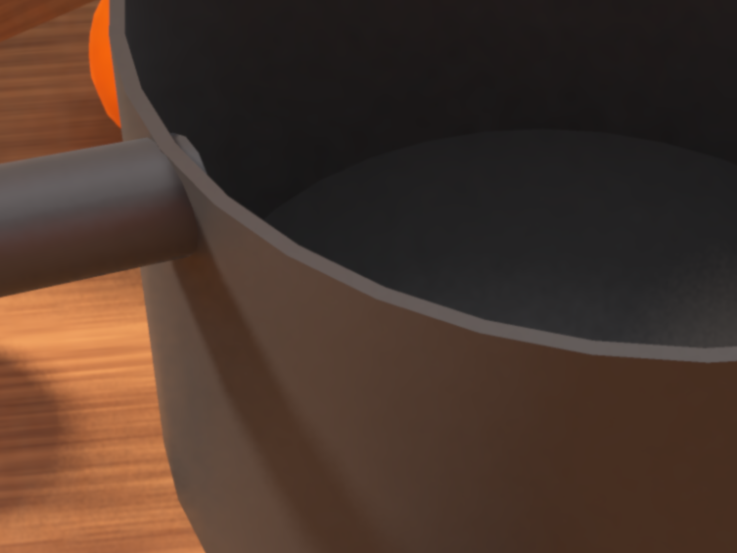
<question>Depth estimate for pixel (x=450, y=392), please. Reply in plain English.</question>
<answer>The camera depth at pixel (x=450, y=392) is 28.8 centimeters.</answer>
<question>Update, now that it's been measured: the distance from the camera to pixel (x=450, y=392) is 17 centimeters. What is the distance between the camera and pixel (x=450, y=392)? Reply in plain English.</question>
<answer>The distance between the lens and pixel (x=450, y=392) is 17 centimeters.</answer>
